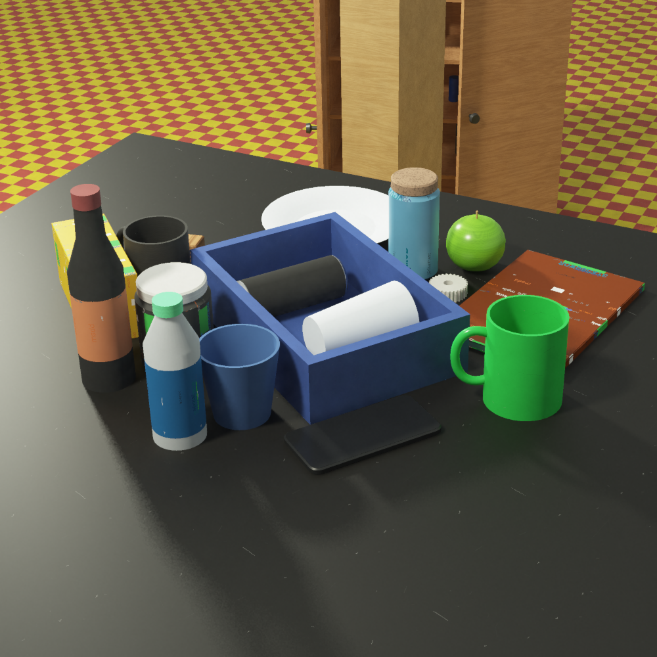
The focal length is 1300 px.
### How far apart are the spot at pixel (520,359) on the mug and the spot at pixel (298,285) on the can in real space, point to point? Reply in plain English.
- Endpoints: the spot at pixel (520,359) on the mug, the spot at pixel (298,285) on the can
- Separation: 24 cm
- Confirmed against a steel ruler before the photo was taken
Measured point to point, the spot at pixel (520,359) on the mug and the spot at pixel (298,285) on the can are 24 cm apart.

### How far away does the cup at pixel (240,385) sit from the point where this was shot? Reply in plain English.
Seen from the camera, the cup at pixel (240,385) lies at a depth of 98.7 cm.

